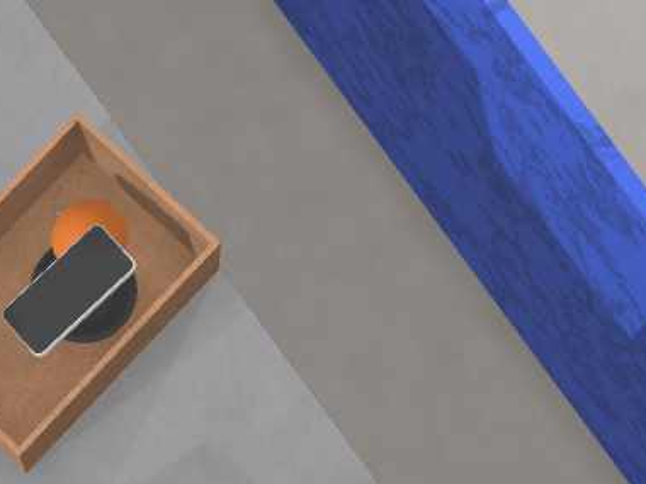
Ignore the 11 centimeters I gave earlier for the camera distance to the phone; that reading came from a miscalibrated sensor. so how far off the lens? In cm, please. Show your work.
True span ≈ 6.5 cm
Edge pixels: (48, 269), (89, 312)
Span in the image = sqrt((89 - 48)^2 + (312 - 269)^2) = 59 px
Focal length ≈ 3390 px
Distance = focal length * true span / span in the image = 3390 * 6.5 / 59 = 373.5 cm
